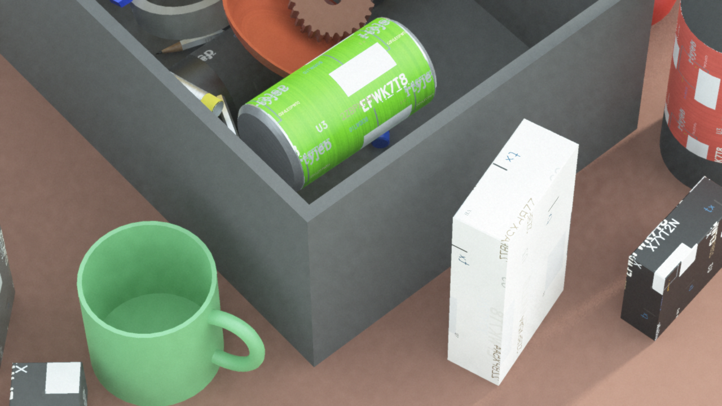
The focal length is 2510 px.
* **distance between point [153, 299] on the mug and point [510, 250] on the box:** 0.3 meters.
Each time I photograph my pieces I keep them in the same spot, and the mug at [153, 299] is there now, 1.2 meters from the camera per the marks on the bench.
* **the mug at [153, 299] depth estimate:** 1.2 meters.
